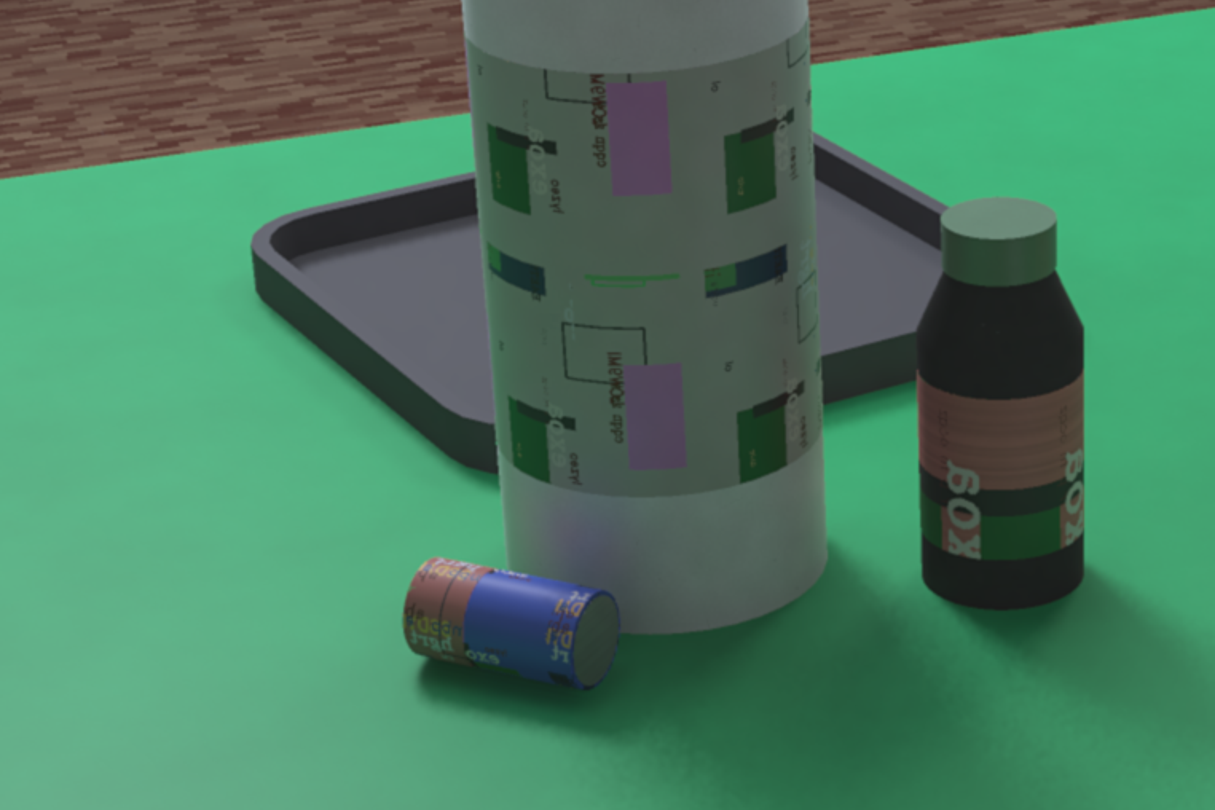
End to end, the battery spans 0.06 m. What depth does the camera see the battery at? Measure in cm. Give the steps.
True size = 6.0 cm (as stated)
Edge pixels: (406, 602), (615, 644)
Apparent size = sqrt((615 - 406)^2 + (644 - 602)^2) = 213 px
Focal length: about 3490 px
Depth = focal length * true size / apparent size = 3490 * 6.0 / 213 = 98.3 cm
